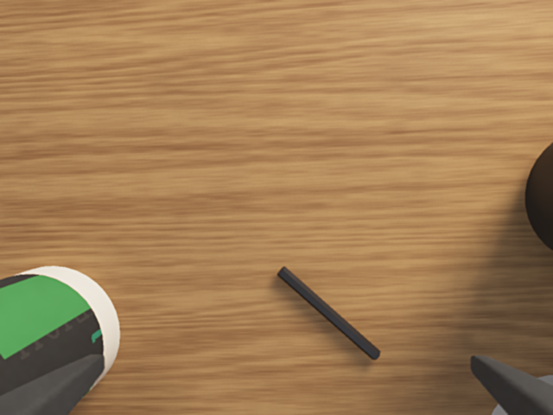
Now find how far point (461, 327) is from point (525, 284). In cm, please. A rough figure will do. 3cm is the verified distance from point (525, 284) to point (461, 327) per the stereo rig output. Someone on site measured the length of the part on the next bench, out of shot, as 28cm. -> 3cm
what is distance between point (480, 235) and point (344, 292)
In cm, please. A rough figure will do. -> about 6cm
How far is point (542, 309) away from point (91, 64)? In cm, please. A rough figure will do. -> about 20cm
